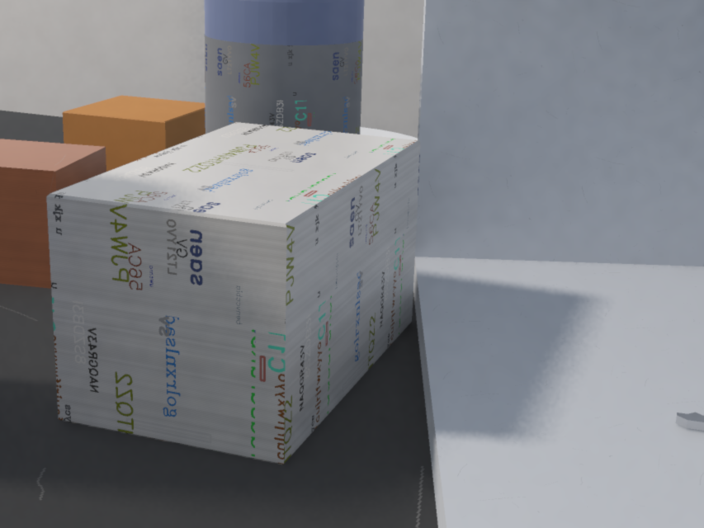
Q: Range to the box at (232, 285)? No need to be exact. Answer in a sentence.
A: The depth is 12 inches.
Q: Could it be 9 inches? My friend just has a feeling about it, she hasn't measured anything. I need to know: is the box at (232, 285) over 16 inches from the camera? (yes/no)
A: No.
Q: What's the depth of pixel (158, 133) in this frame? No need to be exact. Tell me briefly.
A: Looks like 21 inches.
